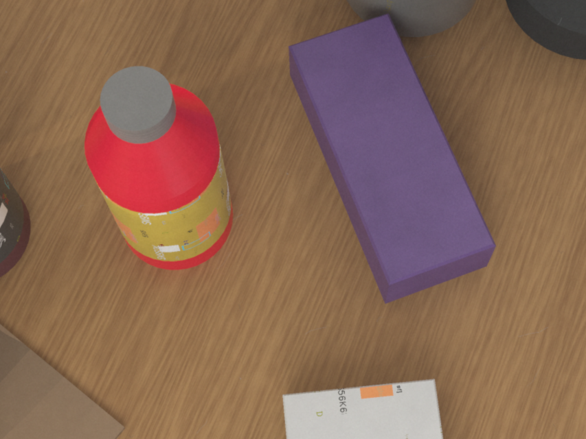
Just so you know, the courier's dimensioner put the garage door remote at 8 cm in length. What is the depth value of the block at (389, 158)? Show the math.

True size ~ 6.1 cm
Endpoints: (333, 178), (443, 133)
Size in pixels = sqrt((443 - 333)**2 + (178 - 133)**2) = 119 px
Focal length ~ 1100 px
Depth = focal length * true size / size in pixels = 1100 * 6.1 / 119 = 56.4 cm
